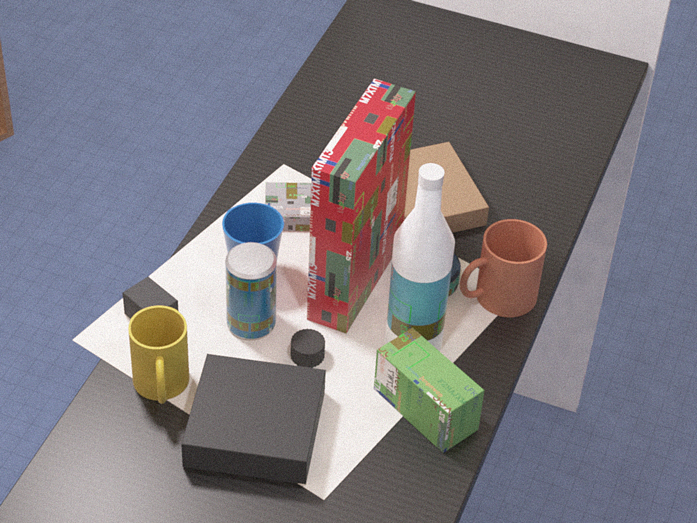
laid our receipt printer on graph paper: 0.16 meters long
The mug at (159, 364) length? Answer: Around 0.13 meters
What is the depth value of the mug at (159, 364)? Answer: Around 1.9 meters
